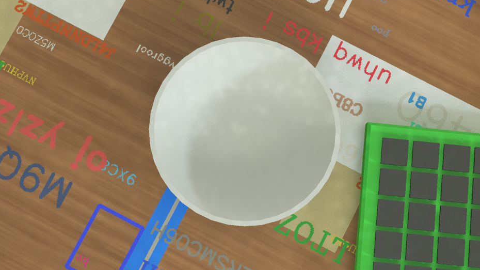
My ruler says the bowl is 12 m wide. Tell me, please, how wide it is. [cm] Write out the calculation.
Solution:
12 m can't be right, so I'll go by the picture.
Depth ≈ 72.7 cm
Edges: (177, 64), (312, 198)
Size in pixels = √((312 - 177)² + (198 - 64)²) = 190 px
Focal length ≈ 1200 px
Actual size = depth · size in pixels / focal length = 72.7 · 190 / 1200 = 11.5 cm
